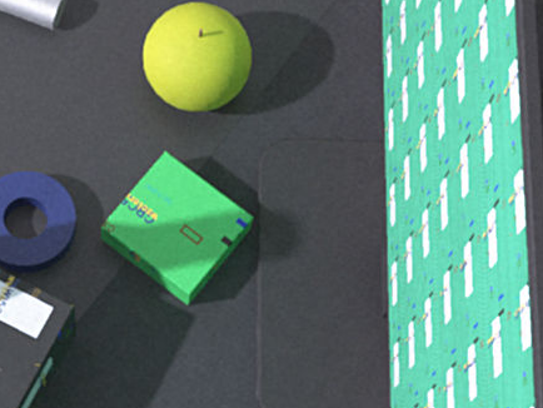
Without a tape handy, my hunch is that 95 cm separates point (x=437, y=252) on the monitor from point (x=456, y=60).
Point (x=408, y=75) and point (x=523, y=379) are 36 cm apart.
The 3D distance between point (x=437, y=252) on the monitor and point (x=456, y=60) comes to 11 cm.
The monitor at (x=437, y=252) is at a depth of 91 cm.
